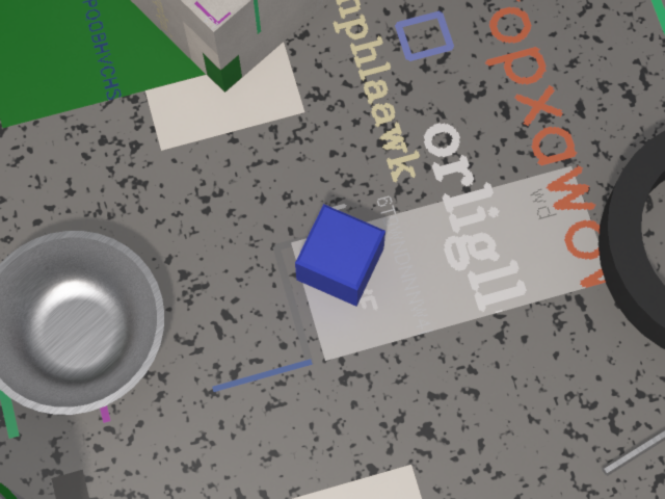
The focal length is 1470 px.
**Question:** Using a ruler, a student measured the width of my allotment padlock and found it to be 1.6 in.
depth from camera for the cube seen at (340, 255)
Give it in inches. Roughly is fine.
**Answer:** 24

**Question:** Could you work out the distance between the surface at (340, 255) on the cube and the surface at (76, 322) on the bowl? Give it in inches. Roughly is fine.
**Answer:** 5

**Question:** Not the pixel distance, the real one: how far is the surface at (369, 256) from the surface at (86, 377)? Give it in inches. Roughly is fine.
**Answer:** 5

